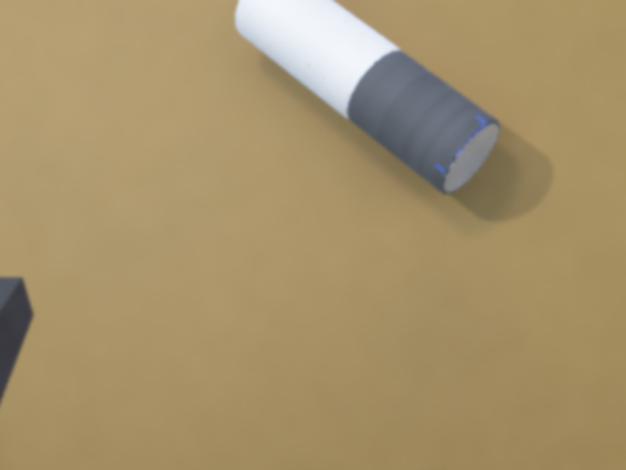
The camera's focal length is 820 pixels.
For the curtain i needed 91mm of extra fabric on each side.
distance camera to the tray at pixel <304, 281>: 201mm
